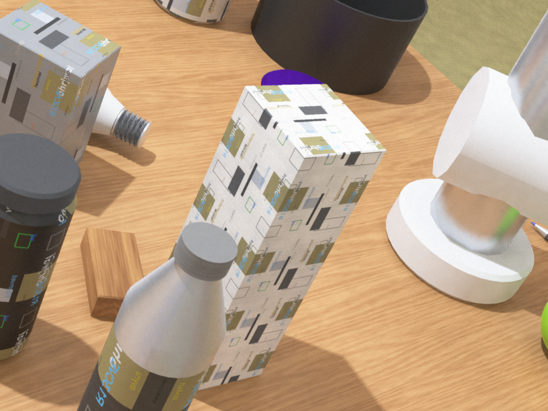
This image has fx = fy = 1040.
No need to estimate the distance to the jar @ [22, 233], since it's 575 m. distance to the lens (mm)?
575 m can't be right. It looks like about 575mm.
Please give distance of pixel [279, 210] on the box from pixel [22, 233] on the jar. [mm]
144mm.
